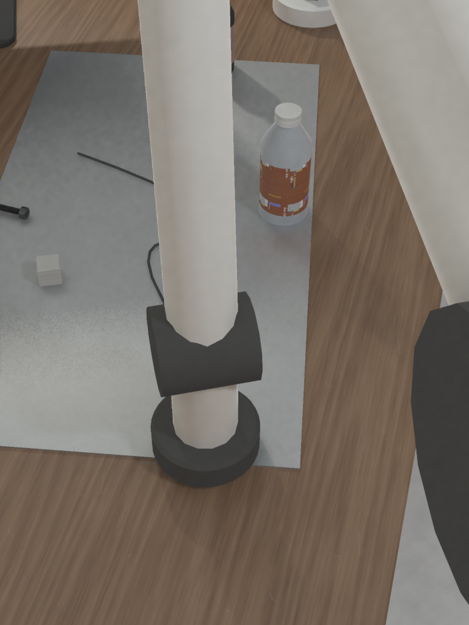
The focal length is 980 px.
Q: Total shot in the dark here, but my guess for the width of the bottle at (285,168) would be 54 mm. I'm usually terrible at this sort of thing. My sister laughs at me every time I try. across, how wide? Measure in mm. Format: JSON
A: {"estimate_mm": 57}
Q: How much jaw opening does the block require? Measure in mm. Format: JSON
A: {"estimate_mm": 25}
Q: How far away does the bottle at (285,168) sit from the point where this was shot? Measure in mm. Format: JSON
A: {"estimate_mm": 1113}
